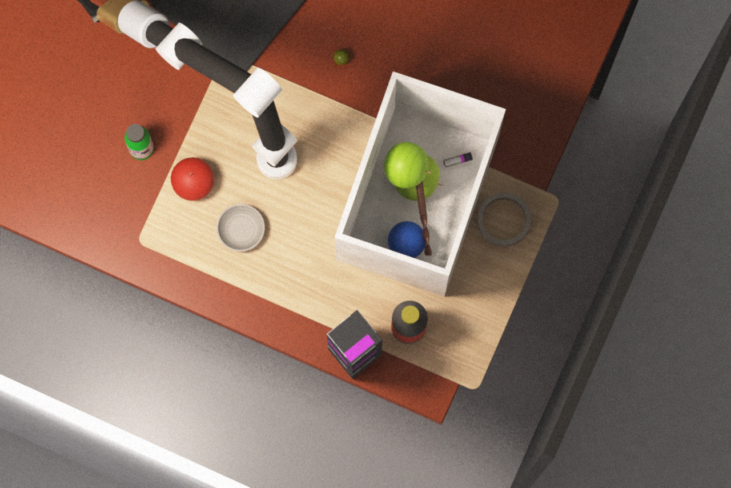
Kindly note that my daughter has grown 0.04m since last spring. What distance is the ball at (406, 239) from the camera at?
The distance from the camera to the ball at (406, 239) is 4.31m.
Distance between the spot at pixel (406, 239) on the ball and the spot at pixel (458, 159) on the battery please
The vector from the spot at pixel (406, 239) on the ball to the spot at pixel (458, 159) on the battery has a length of 0.18m.
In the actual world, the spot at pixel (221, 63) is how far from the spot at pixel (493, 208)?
A straight line from the spot at pixel (221, 63) to the spot at pixel (493, 208) would be 0.62m long.
